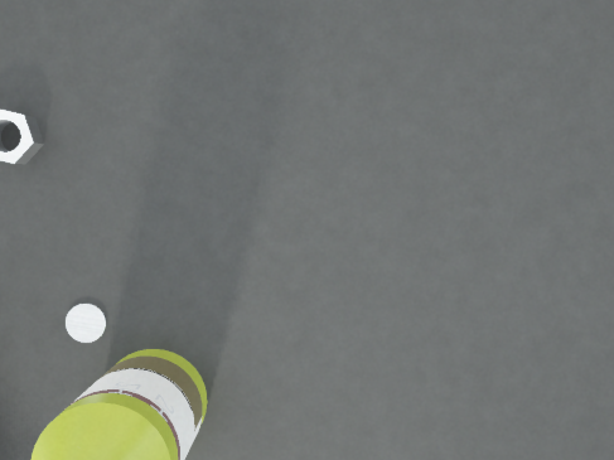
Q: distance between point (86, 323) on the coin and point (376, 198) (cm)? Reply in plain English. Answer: Measured in 3D, the distance from point (86, 323) on the coin to point (376, 198) is 17.3 cm.
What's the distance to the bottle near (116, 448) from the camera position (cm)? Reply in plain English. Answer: Relative to the camera, the bottle near (116, 448) sits at a depth of 26.1 cm.
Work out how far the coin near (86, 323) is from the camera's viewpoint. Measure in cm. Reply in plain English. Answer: The coin near (86, 323) sits 36.1 cm from the camera.
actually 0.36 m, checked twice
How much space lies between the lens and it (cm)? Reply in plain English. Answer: The coin near (86, 323) has a depth from the camera of 36 cm.
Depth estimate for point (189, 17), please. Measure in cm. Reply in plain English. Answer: The distance between the lens and point (189, 17) is 34.9 cm.
